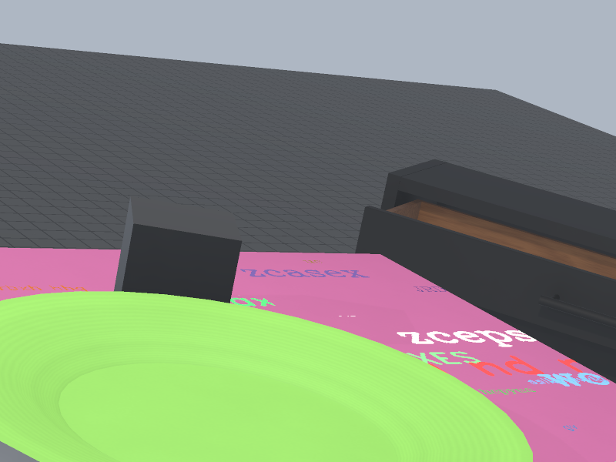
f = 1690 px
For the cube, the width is 3.8 cm.
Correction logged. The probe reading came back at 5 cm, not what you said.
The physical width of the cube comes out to 5 cm.
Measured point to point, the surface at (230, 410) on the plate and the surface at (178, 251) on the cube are 10.4 cm apart.
